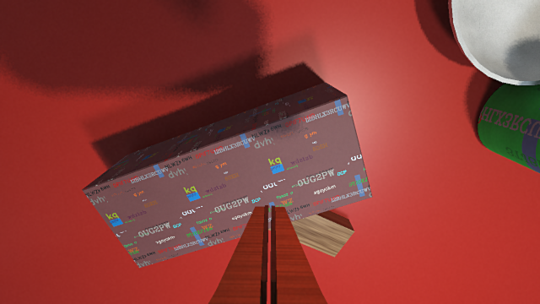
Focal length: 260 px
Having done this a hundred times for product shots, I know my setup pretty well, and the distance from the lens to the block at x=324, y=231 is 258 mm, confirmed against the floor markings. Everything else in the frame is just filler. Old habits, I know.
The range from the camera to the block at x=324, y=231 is 258 mm.
